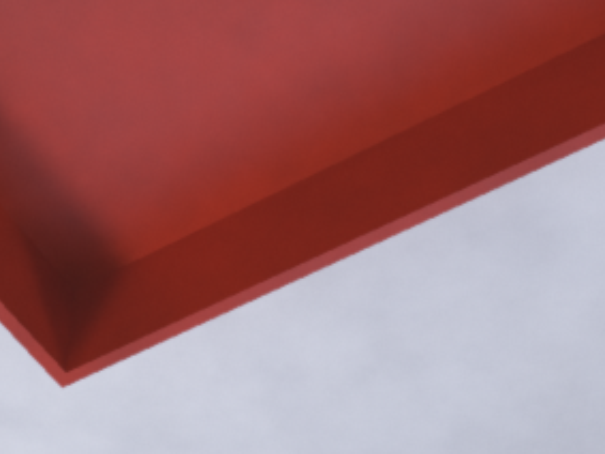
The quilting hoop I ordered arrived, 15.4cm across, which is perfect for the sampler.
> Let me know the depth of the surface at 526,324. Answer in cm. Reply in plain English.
Seen from the camera, the surface at 526,324 lies at a depth of 49.7cm.
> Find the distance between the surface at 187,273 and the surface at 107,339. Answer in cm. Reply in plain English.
The vector from the surface at 187,273 to the surface at 107,339 has a length of 3.9cm.
